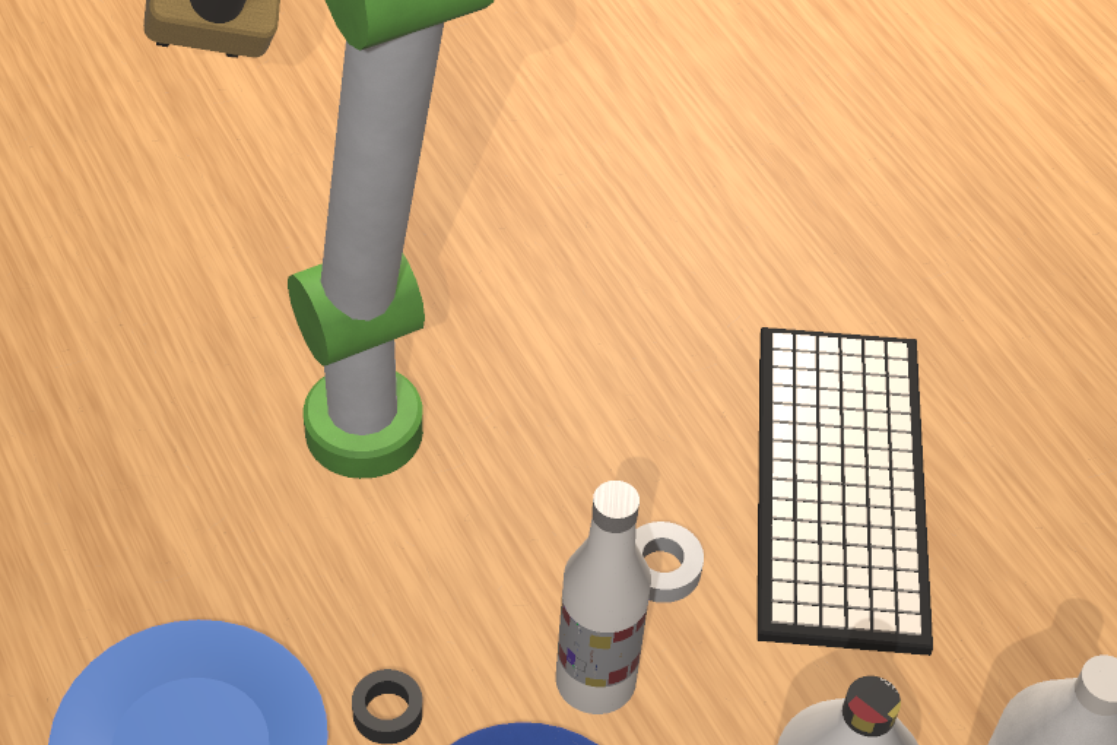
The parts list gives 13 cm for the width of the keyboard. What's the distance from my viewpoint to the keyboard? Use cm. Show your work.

True size = 13.0 cm (from the question)
Edges: (758, 490), (923, 492)
Apparent size = √((923 - 758)² + (492 - 490)²) = 165 px
Focal length ≈ 1930 px
Depth = focal length · true size / apparent size = 1930 · 13.0 / 165 = 152.1 cm
